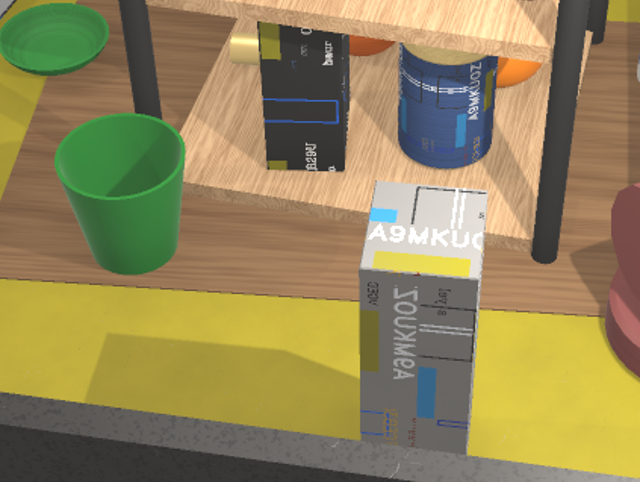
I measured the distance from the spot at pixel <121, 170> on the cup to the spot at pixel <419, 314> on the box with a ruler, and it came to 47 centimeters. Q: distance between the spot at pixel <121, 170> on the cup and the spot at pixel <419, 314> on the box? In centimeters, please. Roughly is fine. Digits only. 47
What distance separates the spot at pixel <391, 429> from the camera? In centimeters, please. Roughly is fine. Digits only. 115
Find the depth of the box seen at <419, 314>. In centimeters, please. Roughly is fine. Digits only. 105
